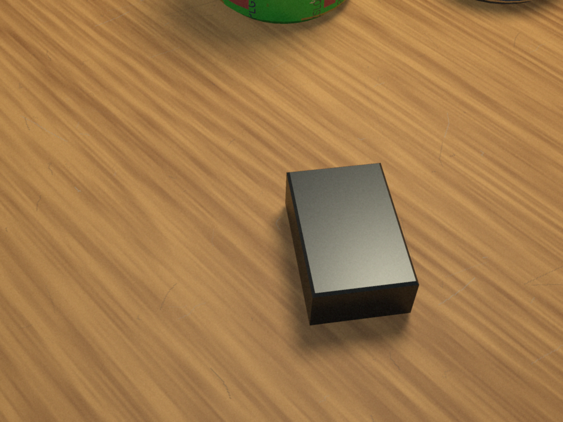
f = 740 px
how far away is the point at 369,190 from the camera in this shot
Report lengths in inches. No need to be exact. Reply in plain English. 11 inches from the camera.
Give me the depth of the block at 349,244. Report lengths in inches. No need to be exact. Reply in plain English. Approximately 11 inches.
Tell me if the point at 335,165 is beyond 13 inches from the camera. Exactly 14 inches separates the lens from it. Yes.
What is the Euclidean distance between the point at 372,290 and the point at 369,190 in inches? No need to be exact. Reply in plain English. I get 2 inches.
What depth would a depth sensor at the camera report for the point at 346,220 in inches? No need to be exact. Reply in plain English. 12 inches from the camera.
